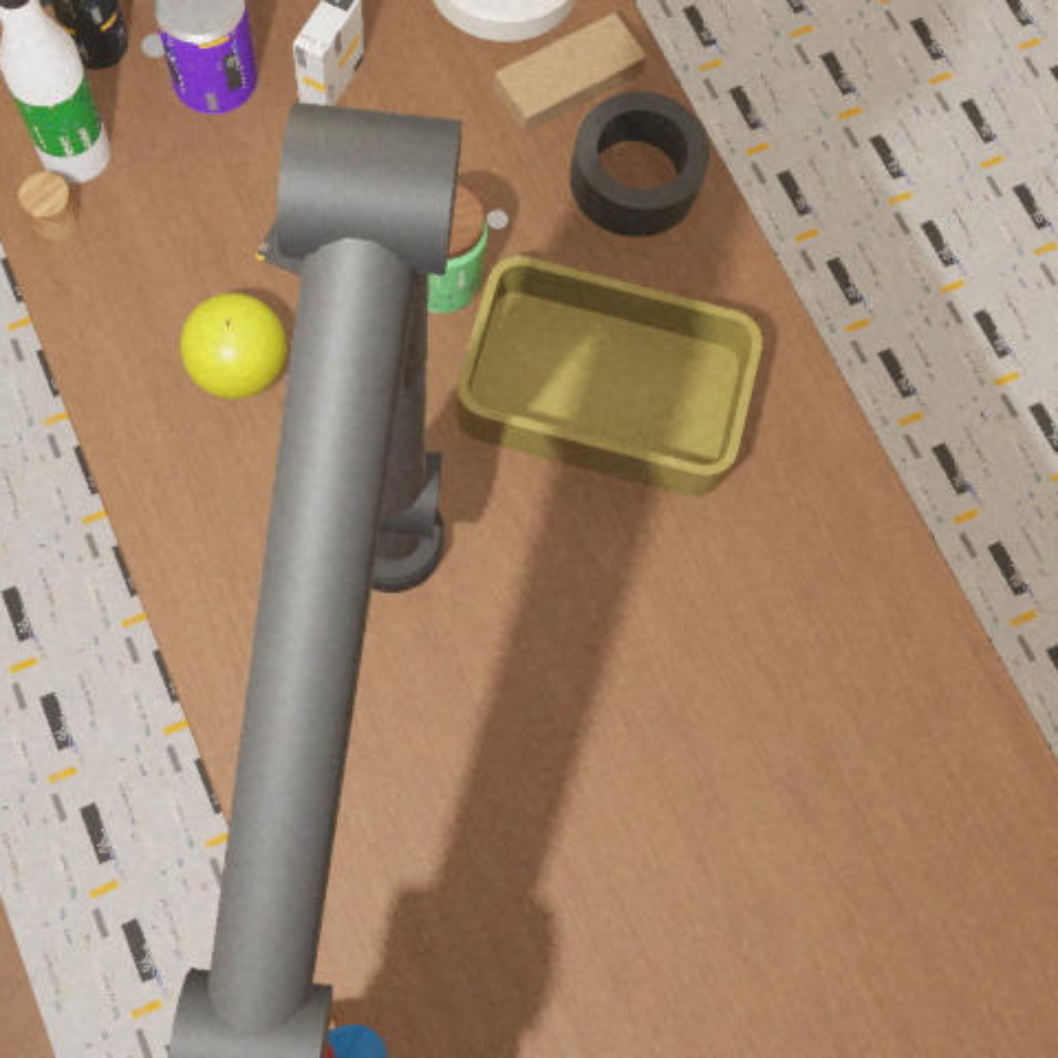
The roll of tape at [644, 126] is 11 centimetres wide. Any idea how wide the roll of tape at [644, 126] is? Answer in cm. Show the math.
True size ≈ 11.0 cm (given)
So the width is 11.0 cm.
